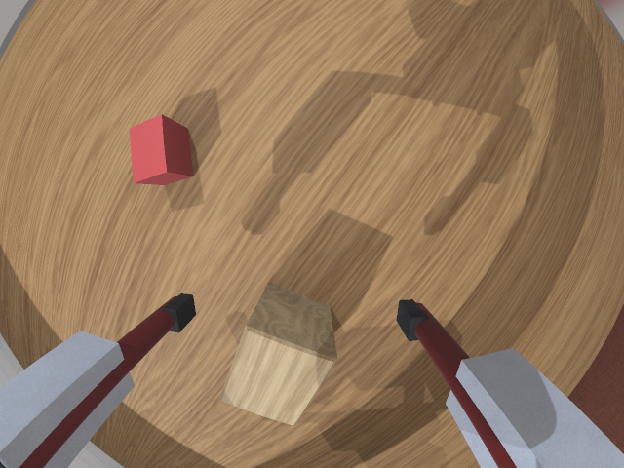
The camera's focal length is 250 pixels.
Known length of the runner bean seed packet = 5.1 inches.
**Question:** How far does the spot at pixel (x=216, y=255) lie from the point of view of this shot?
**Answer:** 6.5 inches.

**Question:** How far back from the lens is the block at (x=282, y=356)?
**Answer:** 4.1 inches.

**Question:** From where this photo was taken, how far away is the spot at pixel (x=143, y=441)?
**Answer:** 7.8 inches.

